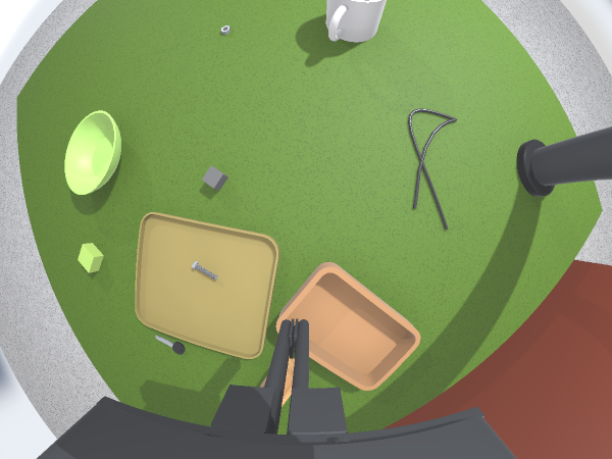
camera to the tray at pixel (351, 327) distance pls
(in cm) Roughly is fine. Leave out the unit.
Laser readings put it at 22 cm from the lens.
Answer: 22
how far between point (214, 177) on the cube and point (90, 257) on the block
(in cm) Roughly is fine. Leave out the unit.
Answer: 18
